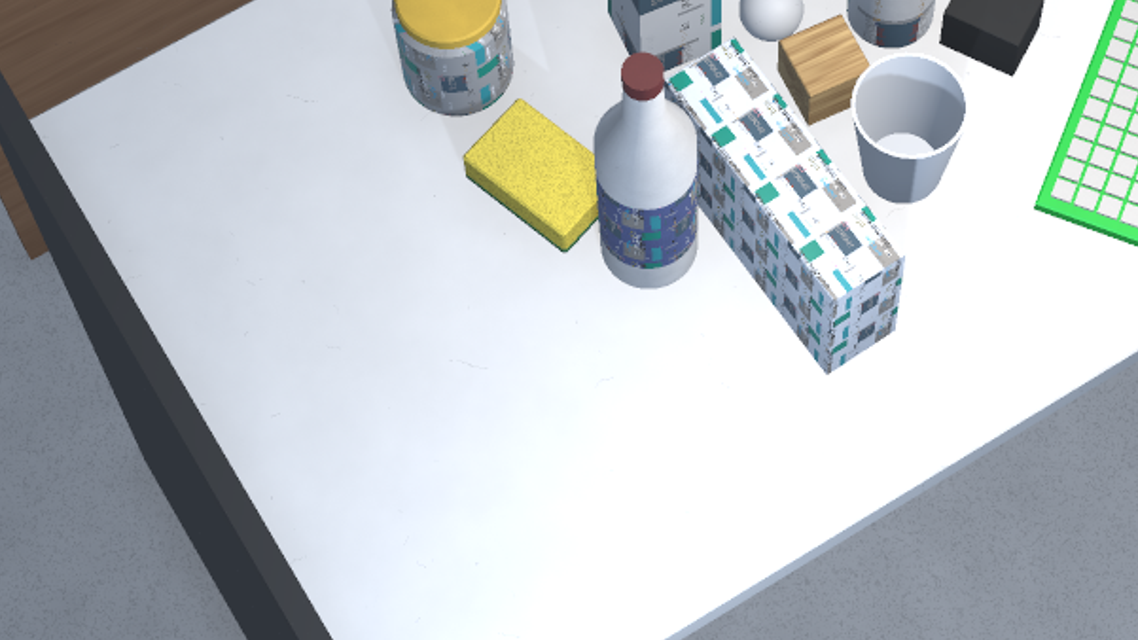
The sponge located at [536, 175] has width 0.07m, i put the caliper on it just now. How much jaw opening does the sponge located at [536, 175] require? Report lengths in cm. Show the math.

Real span = 7.0 cm (as stated)
There's nothing to calculate: the width is 7.0 cm.
